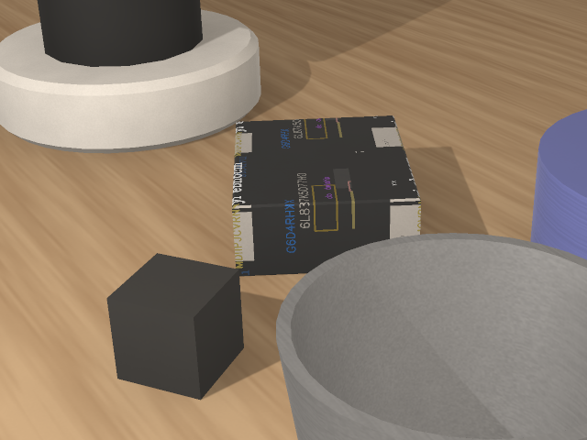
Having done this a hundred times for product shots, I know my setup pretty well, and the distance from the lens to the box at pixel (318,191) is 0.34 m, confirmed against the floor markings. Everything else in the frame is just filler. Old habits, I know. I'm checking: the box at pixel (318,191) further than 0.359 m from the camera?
Nope
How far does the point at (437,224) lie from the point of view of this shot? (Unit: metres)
The depth is 0.374 m.
